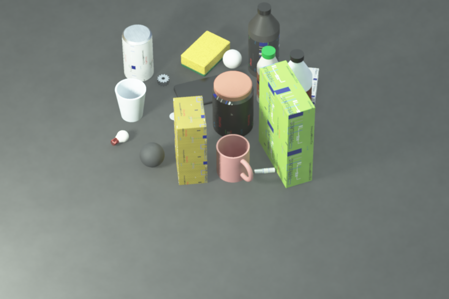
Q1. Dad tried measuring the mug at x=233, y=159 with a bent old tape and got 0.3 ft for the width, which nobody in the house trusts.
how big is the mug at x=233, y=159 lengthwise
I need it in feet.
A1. 0.3 ft

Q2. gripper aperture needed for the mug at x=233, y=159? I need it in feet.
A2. 0.2 ft

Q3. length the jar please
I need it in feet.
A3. 0.5 ft

